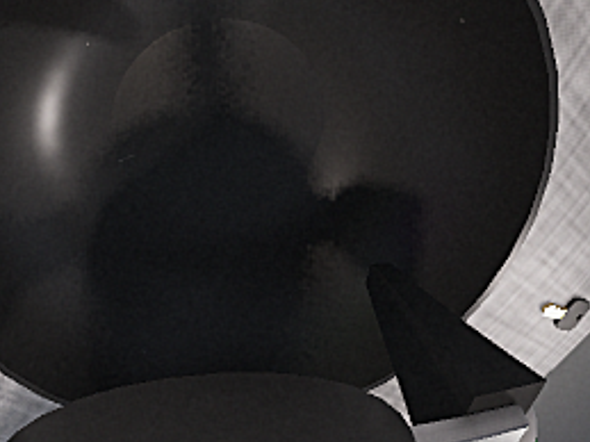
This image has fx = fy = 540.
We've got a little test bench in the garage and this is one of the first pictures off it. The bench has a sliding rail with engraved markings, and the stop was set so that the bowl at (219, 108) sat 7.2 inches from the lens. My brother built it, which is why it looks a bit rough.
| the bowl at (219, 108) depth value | 7.2 inches. |
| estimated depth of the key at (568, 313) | 12.7 inches. |
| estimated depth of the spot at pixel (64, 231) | 7.1 inches. |
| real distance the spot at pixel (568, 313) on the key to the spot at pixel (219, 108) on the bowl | 10.6 inches. |
